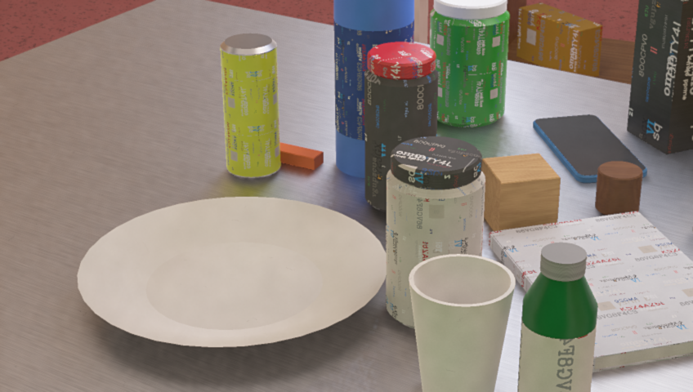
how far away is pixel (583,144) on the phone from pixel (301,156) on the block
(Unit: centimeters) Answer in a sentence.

That's roughly 28.6 centimeters.

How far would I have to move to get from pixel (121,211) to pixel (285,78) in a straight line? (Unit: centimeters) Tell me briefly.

approx 36.9 centimeters

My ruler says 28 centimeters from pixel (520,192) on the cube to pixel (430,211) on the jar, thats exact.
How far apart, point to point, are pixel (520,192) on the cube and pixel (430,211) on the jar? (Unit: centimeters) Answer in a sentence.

It comes to 28 centimeters.

